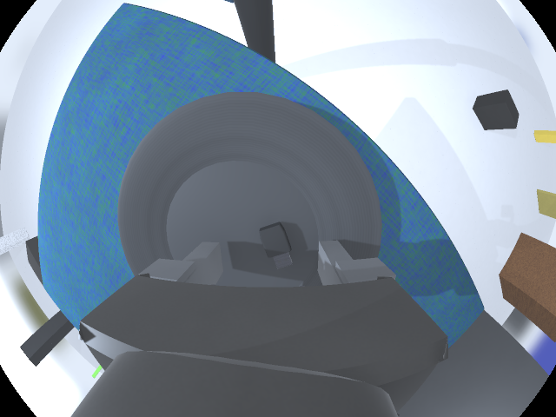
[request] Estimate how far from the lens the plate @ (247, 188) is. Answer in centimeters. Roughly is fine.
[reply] 14 centimeters
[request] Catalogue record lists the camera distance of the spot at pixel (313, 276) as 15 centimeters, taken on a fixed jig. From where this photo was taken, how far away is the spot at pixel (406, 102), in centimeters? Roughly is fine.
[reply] 78 centimeters
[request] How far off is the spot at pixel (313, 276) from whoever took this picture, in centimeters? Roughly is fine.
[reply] 15 centimeters
